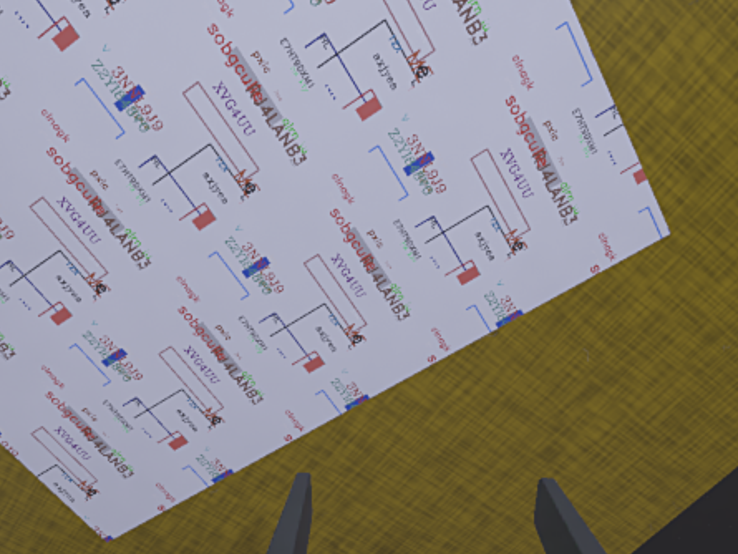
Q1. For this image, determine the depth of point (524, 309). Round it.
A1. 0.19 meters

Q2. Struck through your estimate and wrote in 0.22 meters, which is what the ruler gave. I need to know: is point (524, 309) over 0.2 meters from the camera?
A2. yes

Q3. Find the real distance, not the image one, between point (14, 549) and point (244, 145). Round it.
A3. 0.28 meters

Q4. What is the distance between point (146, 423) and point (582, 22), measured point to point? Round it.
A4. 0.28 meters

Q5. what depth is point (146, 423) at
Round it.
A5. 0.24 meters

